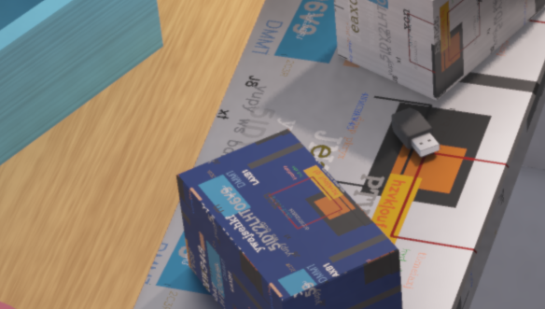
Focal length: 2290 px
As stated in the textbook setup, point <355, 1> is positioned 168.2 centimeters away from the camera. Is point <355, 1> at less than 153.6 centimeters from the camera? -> No.
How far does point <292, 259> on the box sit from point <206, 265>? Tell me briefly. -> Straight-line distance, point <292, 259> on the box to point <206, 265>: 10.5 centimeters.
